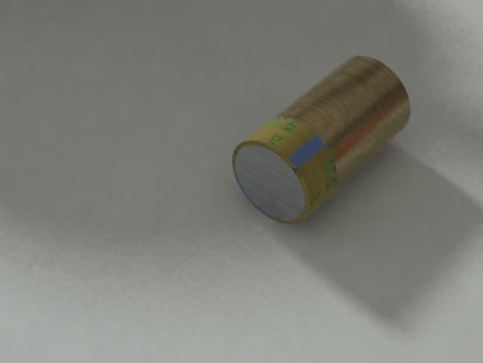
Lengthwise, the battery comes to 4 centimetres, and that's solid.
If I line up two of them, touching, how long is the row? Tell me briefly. That would be 8 centimetres.
